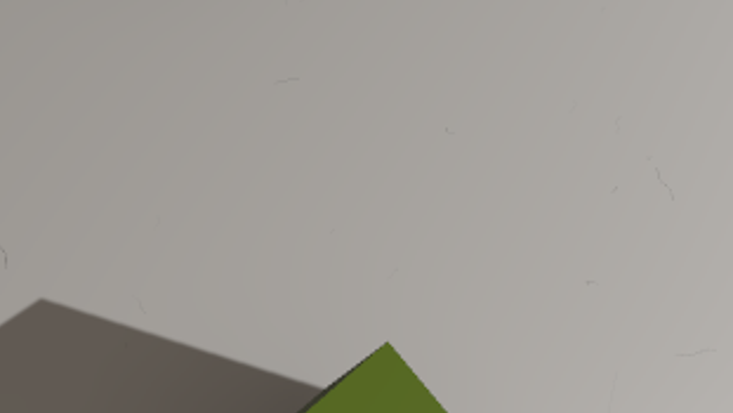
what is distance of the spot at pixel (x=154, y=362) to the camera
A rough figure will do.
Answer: 19 centimeters
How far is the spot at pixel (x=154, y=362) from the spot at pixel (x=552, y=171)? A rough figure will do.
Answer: 12 centimeters
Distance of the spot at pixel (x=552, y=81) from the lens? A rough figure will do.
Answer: 26 centimeters
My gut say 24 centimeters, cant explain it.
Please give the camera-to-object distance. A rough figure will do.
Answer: 26 centimeters
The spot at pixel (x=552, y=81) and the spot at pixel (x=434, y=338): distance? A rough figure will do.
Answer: 9 centimeters
